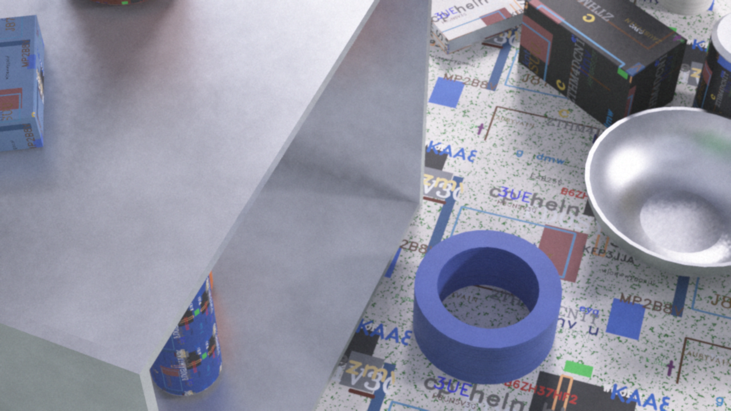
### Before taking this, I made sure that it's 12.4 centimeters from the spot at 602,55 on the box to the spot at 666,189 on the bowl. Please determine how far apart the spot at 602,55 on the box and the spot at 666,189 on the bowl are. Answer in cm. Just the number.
12.4

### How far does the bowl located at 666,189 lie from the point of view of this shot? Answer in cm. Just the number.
110.4

